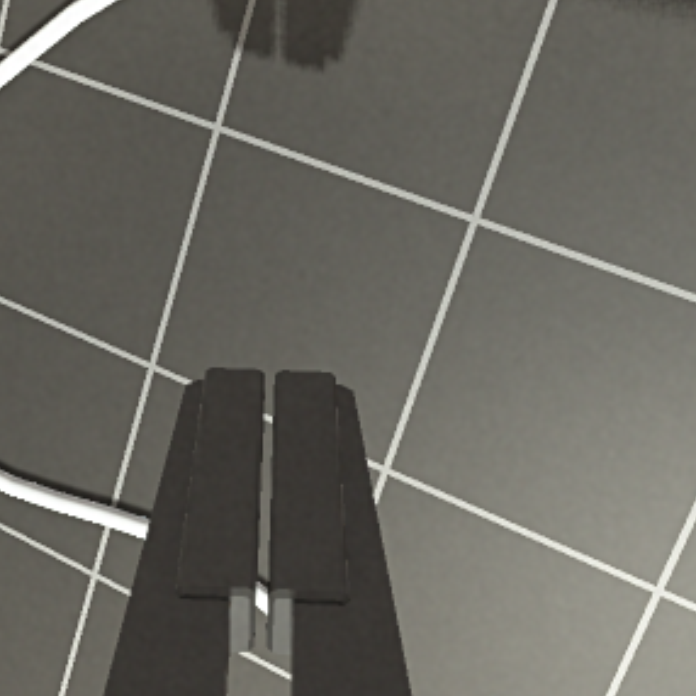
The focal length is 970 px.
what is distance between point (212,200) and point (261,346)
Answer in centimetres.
2.8 centimeters
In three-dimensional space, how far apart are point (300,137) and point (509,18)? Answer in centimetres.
4 centimeters
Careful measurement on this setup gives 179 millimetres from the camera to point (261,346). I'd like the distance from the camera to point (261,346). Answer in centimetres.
17.9 centimeters
